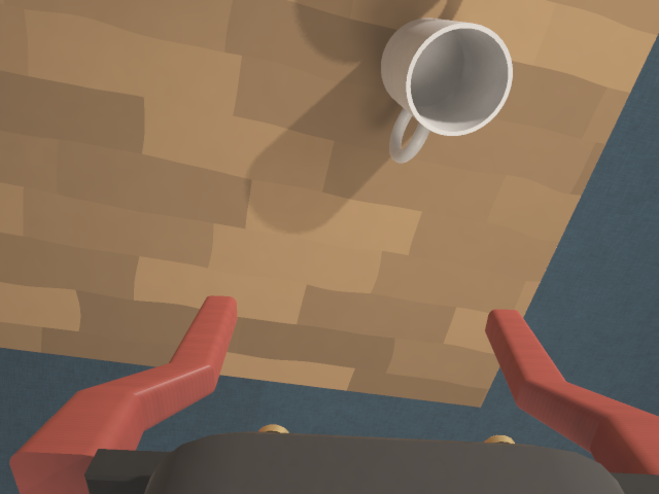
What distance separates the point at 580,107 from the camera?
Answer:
44.9 centimetres
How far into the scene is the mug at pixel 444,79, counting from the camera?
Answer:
42.4 centimetres
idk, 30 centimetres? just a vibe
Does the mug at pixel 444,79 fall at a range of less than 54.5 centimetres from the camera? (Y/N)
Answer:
Y
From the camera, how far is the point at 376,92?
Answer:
42.8 centimetres
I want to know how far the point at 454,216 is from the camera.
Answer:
48.6 centimetres
